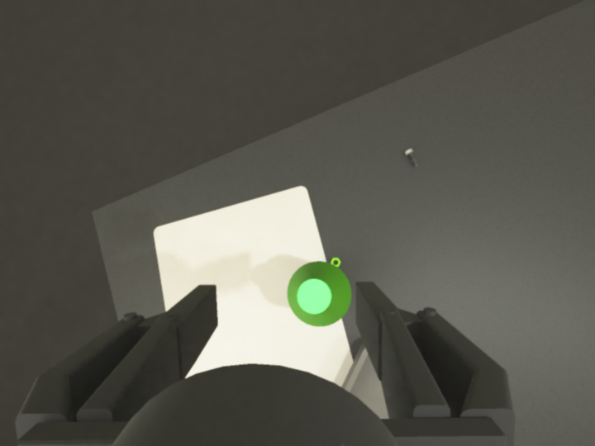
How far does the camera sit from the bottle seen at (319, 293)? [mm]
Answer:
roughly 281 mm
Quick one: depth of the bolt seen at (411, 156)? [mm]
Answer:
roughly 487 mm
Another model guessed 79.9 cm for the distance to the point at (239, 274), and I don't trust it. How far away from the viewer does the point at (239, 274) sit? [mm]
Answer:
roughly 499 mm
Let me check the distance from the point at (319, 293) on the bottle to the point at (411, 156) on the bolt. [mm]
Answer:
roughly 307 mm
